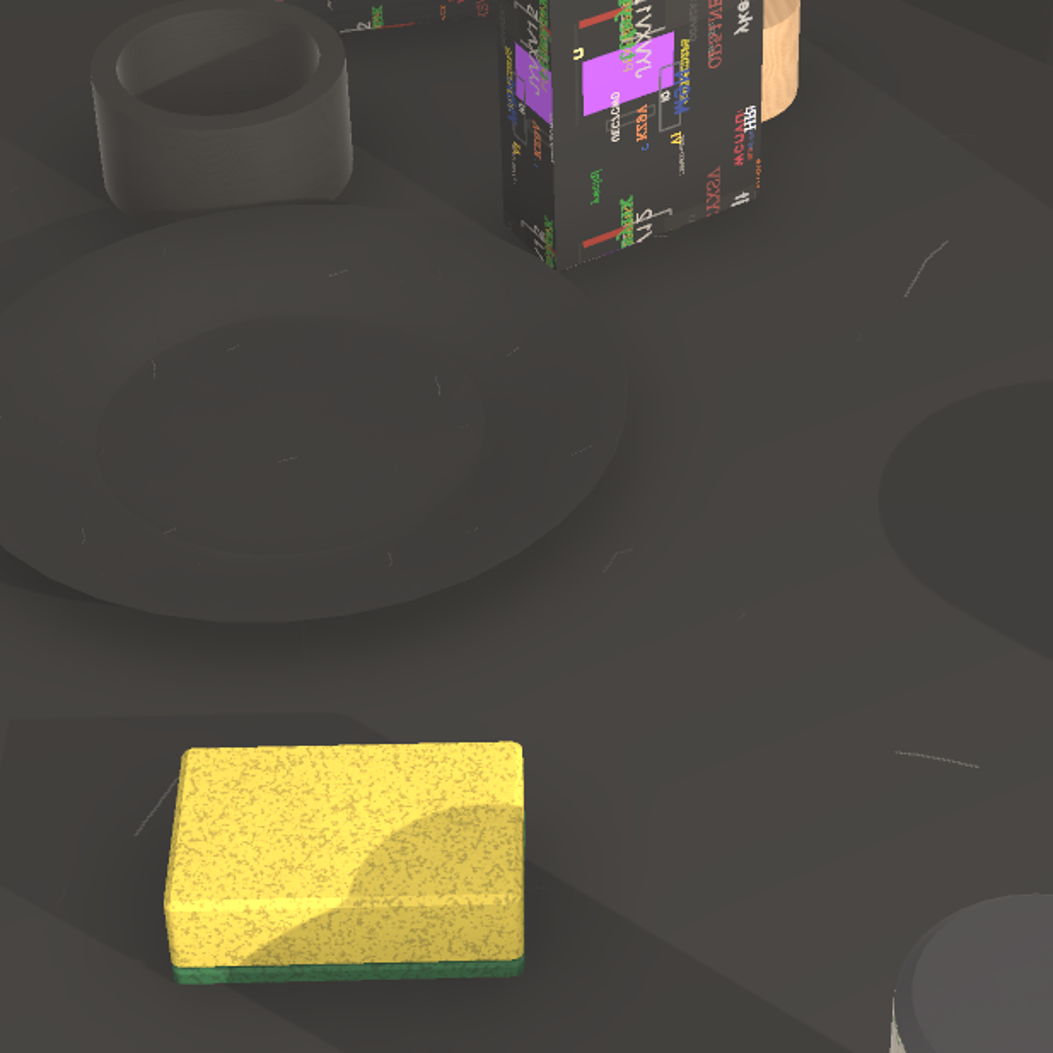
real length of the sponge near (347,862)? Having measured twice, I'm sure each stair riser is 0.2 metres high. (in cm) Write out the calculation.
Distance: about 88.5 cm
Endpoints: (170, 866), (525, 859)
Span in pixels = sqrt((525 - 170)^2 + (866 - 859)^2) = 355 px
Focal length: about 3170 px
Physical span = distance * span in pixels / focal length = 88.5 * 355 / 3170 = 9.9 cm
